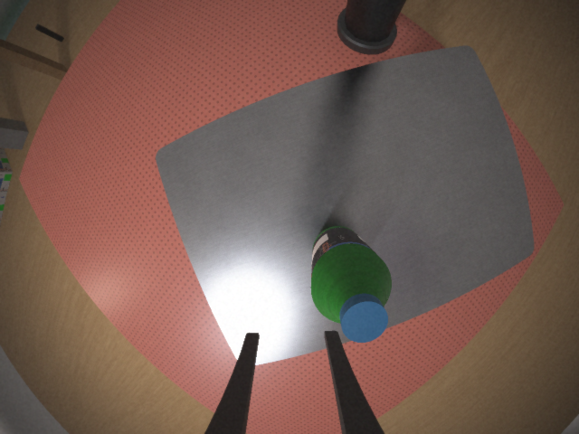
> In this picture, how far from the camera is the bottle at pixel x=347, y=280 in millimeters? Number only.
178
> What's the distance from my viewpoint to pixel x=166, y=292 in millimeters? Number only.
381
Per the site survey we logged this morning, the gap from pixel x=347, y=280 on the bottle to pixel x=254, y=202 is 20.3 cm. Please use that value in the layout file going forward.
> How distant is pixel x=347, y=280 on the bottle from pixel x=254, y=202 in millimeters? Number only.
203
